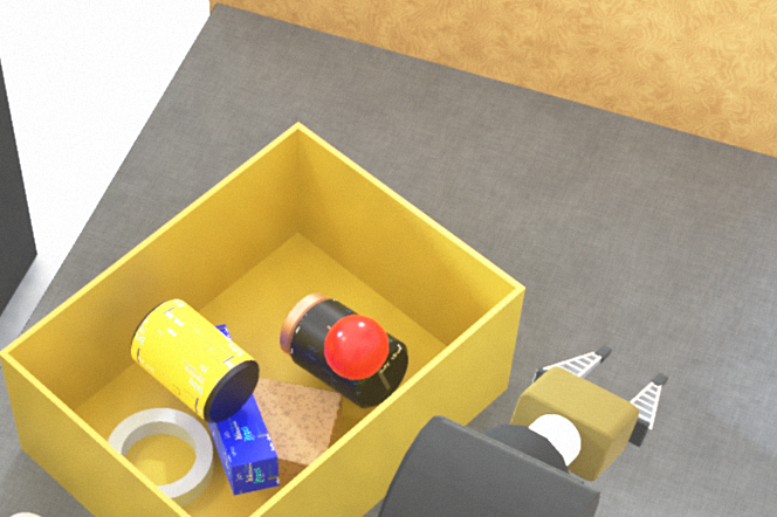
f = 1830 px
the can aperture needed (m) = 0.07
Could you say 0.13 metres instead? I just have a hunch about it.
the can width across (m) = 0.07
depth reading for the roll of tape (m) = 1.84
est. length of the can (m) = 0.13
